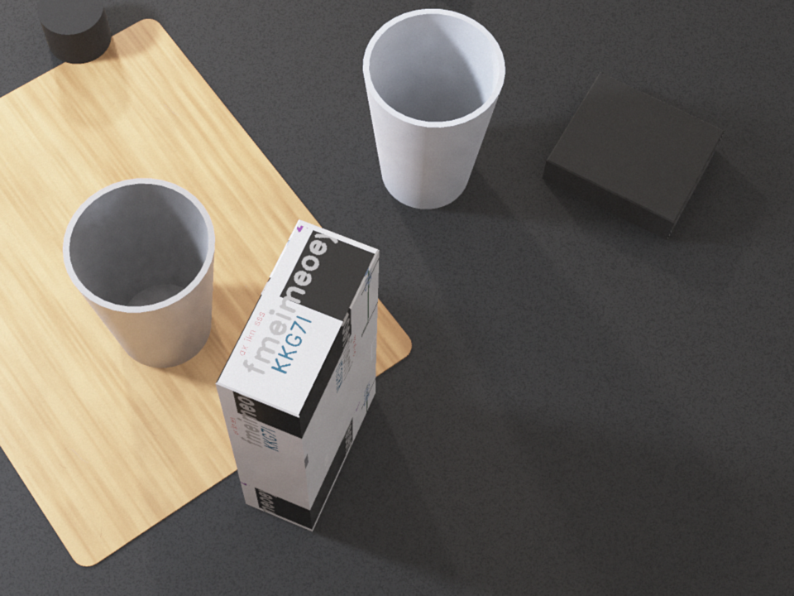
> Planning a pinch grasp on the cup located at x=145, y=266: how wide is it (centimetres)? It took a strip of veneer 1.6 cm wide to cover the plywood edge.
7 cm
